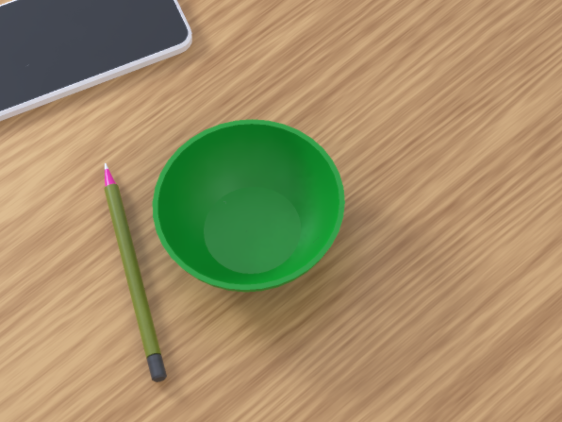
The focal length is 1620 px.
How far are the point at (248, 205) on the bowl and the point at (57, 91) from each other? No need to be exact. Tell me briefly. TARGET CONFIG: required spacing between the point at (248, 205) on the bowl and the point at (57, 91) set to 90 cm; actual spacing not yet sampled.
Around 14 cm, point to point.
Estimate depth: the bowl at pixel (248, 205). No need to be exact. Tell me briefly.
Looks like 92 cm.
